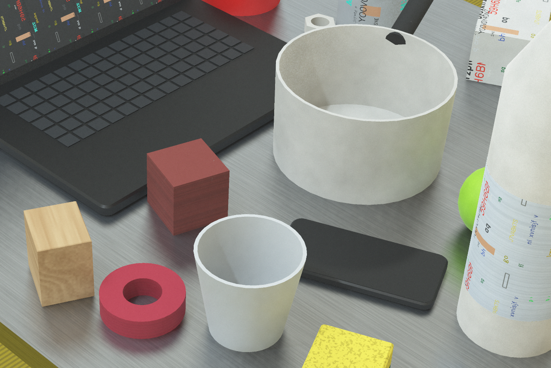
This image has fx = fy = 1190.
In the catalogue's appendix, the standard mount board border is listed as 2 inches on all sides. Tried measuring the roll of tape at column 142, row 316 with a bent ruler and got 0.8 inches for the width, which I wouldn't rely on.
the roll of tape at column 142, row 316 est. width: 2.7 inches
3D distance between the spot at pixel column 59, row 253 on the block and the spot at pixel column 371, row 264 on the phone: 10.5 inches
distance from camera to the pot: 47.9 inches
